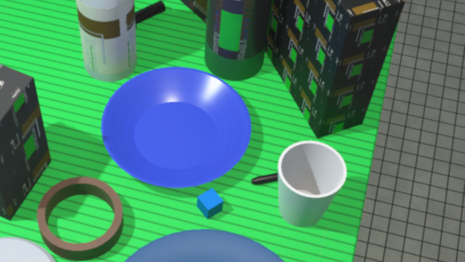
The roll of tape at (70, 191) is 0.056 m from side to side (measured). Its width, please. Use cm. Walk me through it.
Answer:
True span = 5.6 cm, as given
Answer: 5.6 cm
